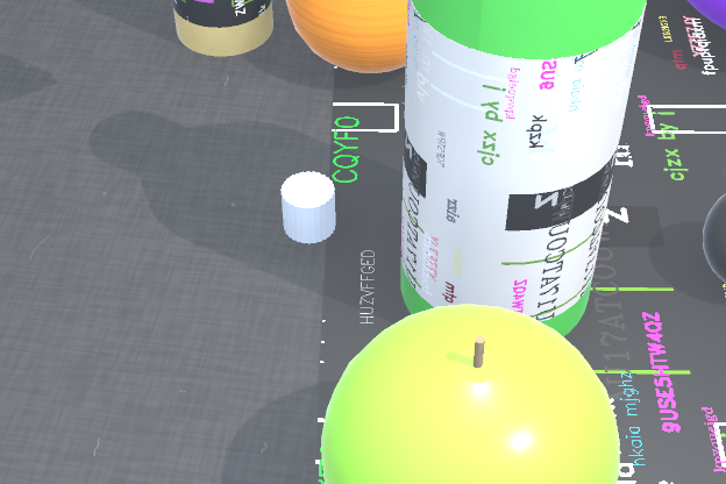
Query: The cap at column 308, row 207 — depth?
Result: 0.45m
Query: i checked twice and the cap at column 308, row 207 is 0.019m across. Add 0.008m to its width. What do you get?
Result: 0.027m
